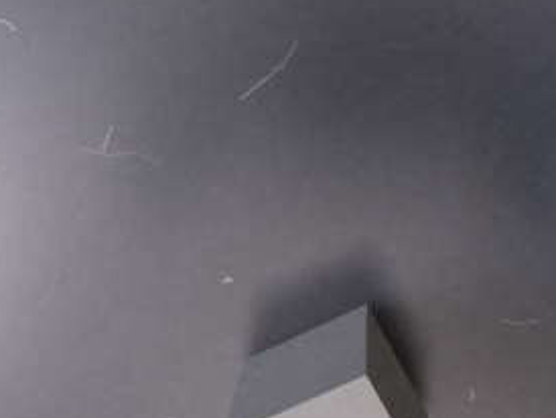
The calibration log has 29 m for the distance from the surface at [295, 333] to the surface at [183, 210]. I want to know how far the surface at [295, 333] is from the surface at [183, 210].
Roughly 29 mm. The 29 m figure must have the wrong number or unit.

